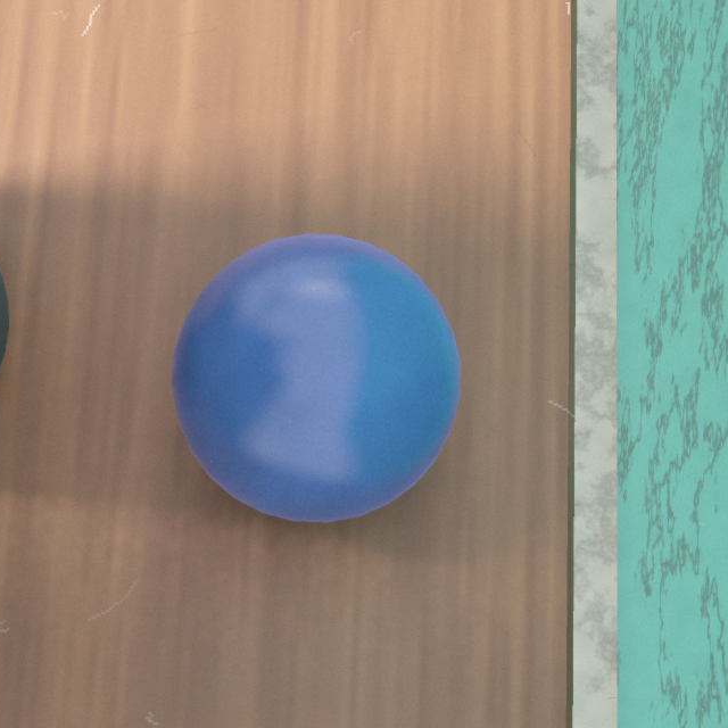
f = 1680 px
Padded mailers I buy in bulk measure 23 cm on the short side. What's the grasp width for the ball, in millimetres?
Probably around 64 mm.
